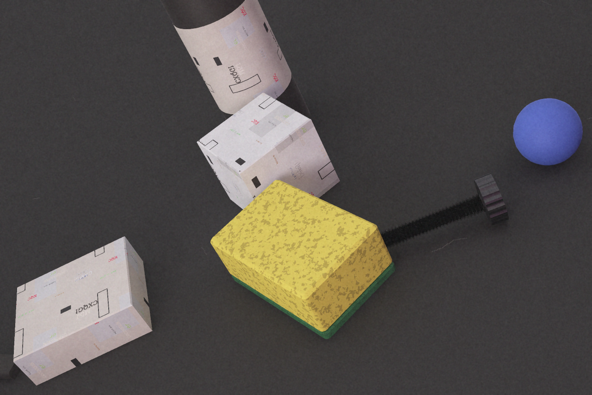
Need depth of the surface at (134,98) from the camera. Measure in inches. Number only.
30.4
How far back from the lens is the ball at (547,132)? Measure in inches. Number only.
19
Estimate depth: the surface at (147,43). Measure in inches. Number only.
33.4
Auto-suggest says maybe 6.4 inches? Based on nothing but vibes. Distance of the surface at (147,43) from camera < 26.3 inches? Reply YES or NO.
NO
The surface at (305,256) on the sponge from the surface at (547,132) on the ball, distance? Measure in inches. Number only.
6.2
